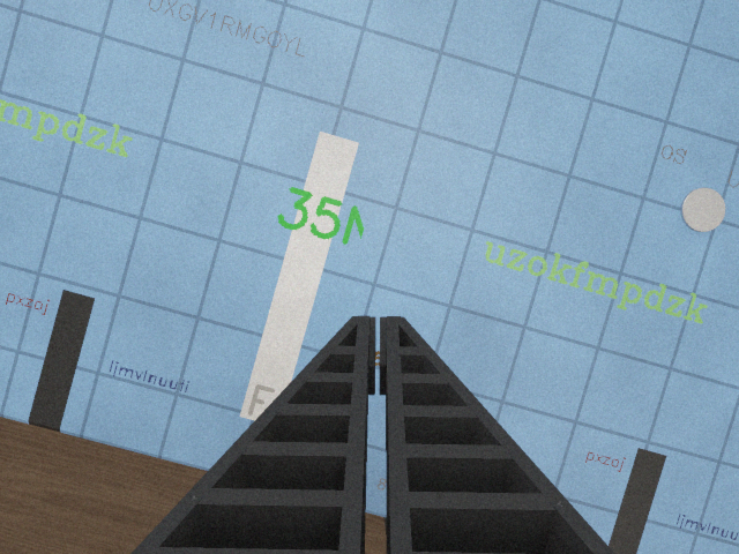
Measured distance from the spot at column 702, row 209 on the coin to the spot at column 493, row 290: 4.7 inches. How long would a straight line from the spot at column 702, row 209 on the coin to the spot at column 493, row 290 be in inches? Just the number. 4.7
